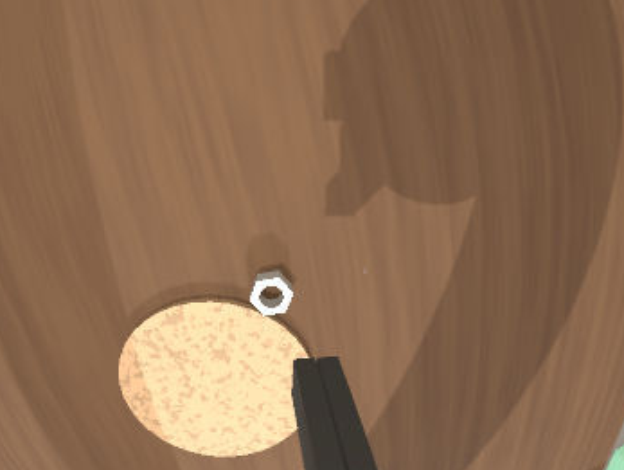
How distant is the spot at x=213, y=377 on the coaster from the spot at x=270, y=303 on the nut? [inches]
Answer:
Approx. 1.9 in.
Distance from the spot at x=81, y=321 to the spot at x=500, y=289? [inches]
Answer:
Approx. 8.1 in.
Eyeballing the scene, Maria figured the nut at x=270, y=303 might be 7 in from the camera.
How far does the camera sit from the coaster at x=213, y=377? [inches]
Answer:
Approx. 7.1 in.
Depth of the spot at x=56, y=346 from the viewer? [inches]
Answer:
Approx. 6.8 in.
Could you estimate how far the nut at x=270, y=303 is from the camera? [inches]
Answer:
Approx. 6.8 in.
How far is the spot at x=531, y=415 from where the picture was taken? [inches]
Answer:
Approx. 8.7 in.
